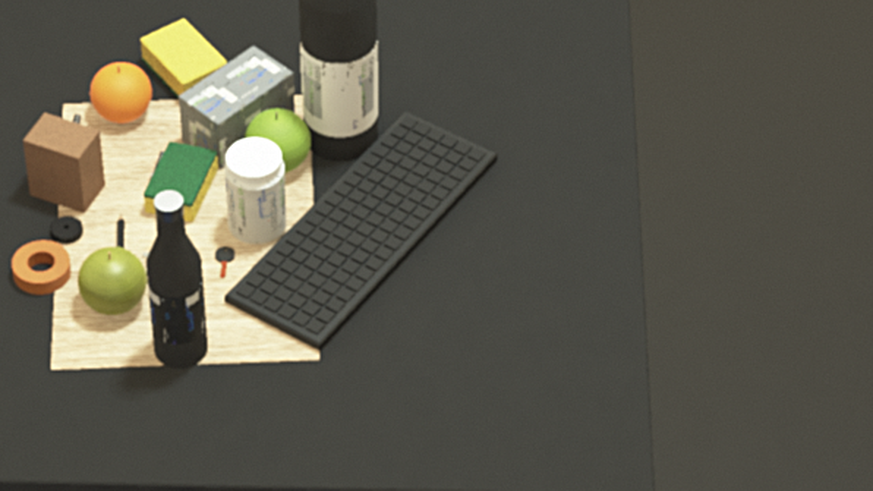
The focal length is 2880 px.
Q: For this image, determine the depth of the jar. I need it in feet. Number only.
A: 10.5
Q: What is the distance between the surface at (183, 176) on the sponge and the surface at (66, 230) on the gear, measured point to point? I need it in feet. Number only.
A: 0.5
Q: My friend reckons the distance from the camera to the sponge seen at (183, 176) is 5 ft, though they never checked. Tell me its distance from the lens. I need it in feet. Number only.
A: 10.9
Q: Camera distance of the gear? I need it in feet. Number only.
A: 10.8
